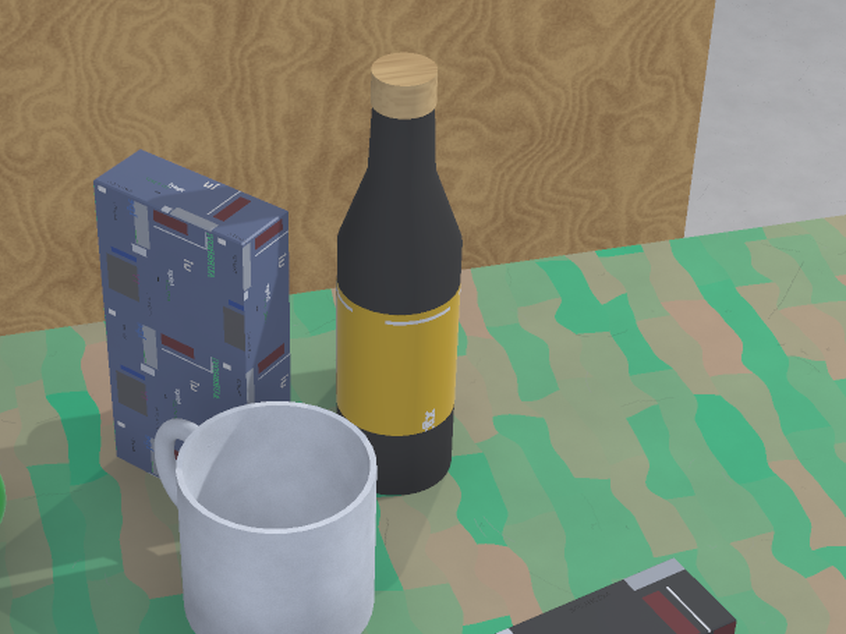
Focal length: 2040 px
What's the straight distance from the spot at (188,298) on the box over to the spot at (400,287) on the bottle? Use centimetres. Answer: 10 cm
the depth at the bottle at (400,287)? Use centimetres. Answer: 95.7 cm
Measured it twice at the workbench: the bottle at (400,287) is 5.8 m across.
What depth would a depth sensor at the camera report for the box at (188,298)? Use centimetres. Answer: 95.8 cm
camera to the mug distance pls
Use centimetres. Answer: 90.9 cm
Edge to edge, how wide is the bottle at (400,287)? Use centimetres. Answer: That 5.8 m doesn't fit this picture. I'd estimate 5.8 cm.
